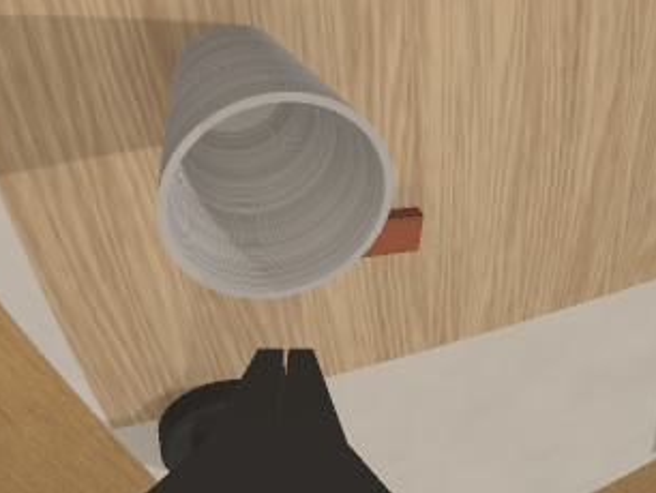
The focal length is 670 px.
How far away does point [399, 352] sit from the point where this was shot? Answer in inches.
about 16.4 in
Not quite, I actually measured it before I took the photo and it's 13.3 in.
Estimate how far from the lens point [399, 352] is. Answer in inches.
13.3 in
